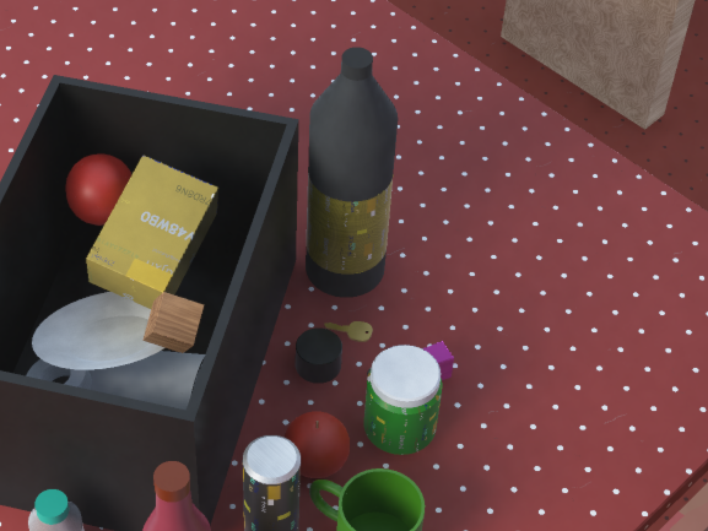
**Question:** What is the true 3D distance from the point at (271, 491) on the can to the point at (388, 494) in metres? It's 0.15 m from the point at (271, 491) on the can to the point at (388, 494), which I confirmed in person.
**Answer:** 0.15

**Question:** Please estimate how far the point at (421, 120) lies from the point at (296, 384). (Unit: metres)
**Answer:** 0.43

